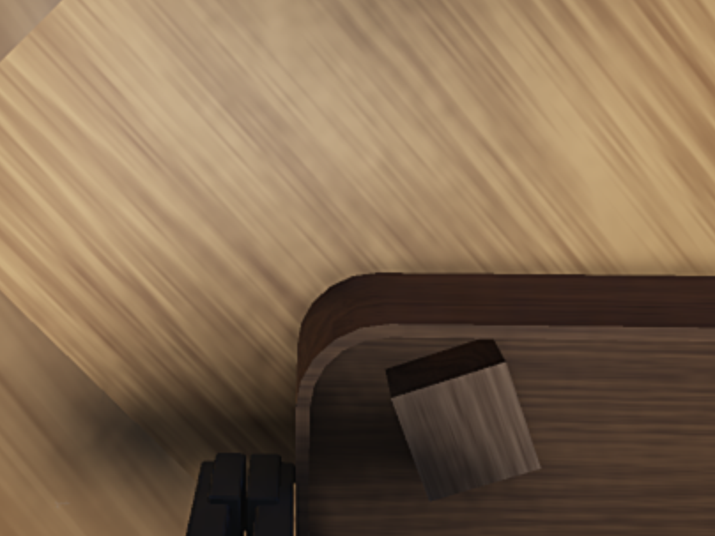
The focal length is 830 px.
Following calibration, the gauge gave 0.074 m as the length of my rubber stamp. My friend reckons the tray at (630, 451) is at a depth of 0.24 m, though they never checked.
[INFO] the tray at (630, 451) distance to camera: 0.195 m
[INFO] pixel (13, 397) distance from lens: 0.186 m
